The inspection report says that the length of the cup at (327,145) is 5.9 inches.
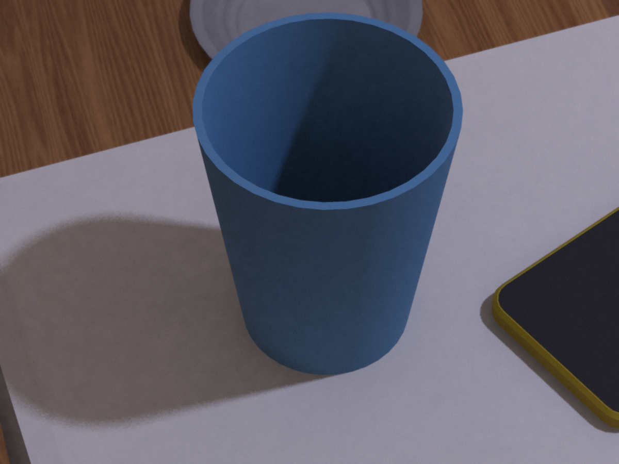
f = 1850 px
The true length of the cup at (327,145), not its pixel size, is 5.9 inches.
